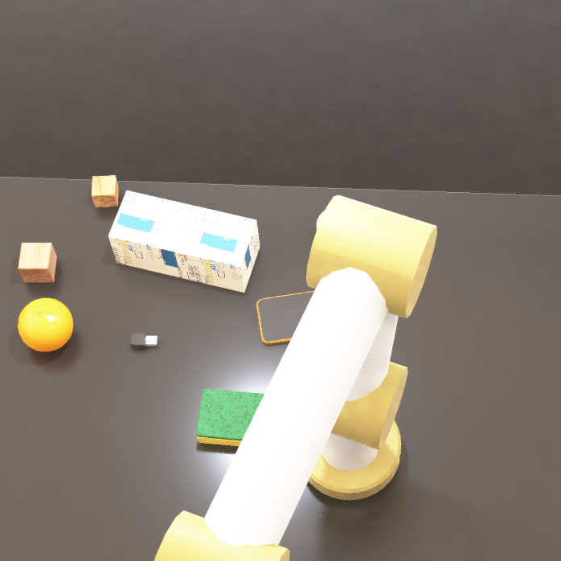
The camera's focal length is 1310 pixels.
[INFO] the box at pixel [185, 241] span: 0.2 meters.
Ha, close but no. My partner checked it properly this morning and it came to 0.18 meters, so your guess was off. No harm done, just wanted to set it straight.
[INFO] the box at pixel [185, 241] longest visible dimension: 0.18 meters.
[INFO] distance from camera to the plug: 1.6 meters.
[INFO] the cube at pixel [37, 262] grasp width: 0.04 meters.
